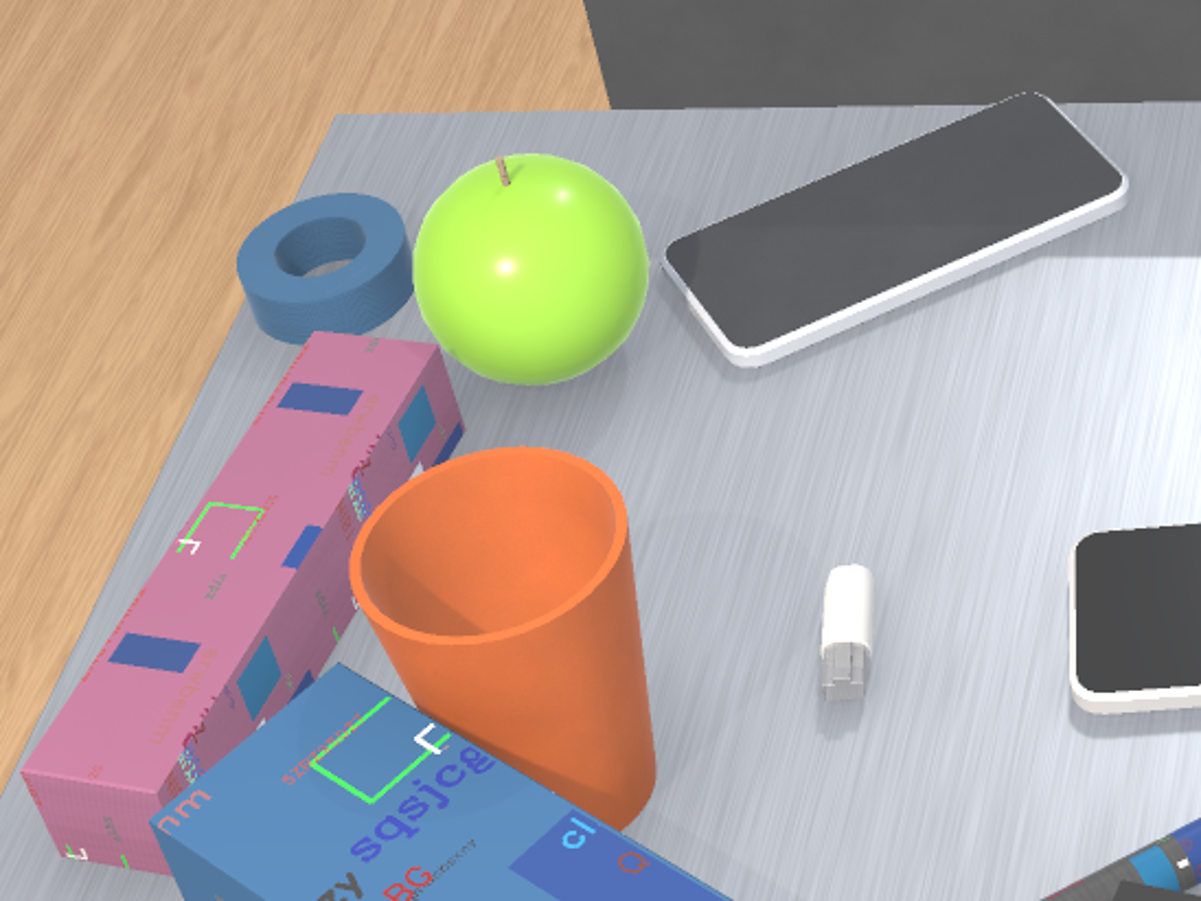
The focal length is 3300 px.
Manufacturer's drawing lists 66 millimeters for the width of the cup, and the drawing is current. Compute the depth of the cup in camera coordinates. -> 918 millimeters
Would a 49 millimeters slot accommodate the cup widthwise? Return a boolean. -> false
